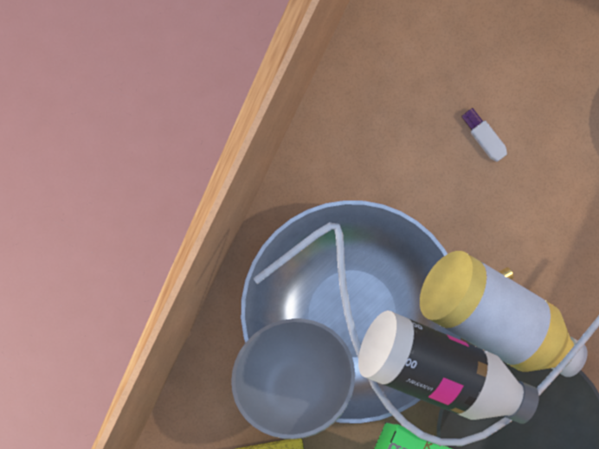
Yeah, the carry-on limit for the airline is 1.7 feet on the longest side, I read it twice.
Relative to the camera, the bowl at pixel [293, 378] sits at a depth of 4.8 feet.
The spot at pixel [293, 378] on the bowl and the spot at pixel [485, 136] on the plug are 0.9 feet apart.
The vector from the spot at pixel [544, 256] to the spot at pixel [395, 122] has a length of 0.6 feet.
